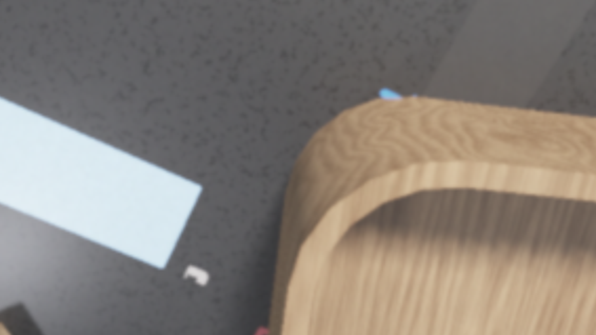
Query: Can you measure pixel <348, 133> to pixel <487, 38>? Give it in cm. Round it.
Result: 6
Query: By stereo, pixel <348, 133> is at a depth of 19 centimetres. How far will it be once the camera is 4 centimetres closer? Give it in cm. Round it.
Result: 15
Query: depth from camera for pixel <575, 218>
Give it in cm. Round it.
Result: 22
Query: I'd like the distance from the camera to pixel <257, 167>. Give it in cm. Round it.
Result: 22
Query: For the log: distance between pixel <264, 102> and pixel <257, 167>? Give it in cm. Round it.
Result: 2
